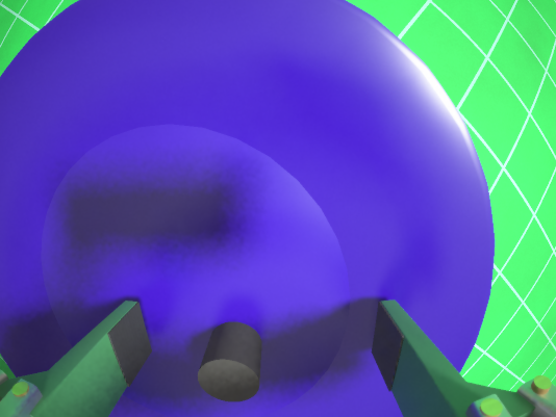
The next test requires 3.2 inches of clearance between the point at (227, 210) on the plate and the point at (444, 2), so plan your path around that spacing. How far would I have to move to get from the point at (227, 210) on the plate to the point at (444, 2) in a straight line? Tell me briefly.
About 4.6 inches.
